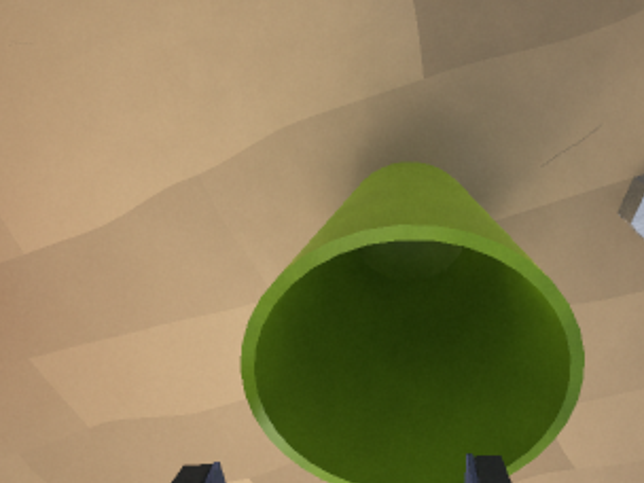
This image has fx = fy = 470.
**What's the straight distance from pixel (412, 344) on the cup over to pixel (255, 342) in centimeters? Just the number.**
7.8

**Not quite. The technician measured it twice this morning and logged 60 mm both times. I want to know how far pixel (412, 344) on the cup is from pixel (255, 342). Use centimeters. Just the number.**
6

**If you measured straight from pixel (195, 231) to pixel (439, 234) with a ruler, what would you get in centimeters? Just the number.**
11.1

